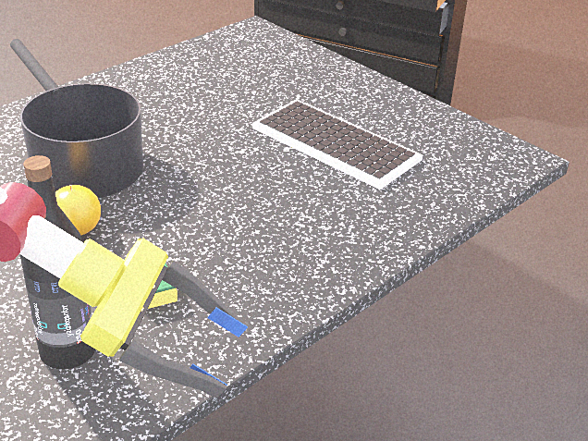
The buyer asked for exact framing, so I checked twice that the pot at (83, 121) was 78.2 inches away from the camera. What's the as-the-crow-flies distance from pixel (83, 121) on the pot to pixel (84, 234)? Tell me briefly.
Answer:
14.3 inches
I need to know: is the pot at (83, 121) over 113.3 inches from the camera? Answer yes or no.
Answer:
no
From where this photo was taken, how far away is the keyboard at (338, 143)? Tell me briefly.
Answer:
The camera is 78.9 inches from the keyboard at (338, 143).
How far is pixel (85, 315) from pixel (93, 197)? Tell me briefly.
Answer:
Straight line: 14.1 inches.
